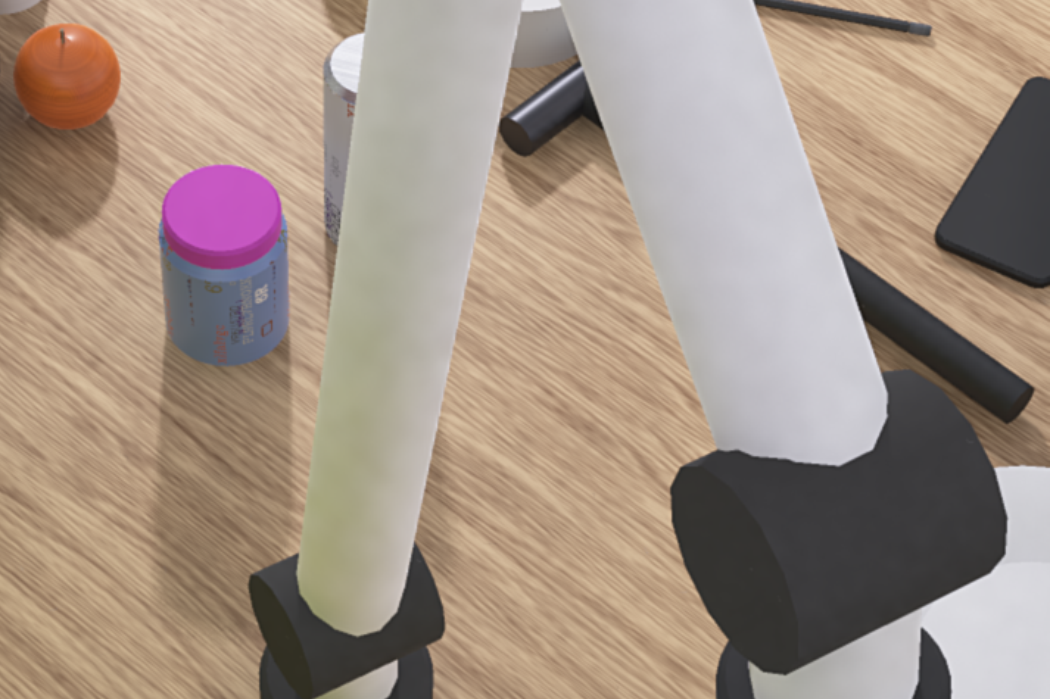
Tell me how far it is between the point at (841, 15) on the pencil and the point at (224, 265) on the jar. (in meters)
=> ~0.45 m
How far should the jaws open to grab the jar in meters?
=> I'd estimate 0.07 m.
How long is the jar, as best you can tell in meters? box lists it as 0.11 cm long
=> 0.11 cm can't be right. It looks like about 0.11 m.
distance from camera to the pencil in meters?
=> The camera is 1.71 m from the pencil.
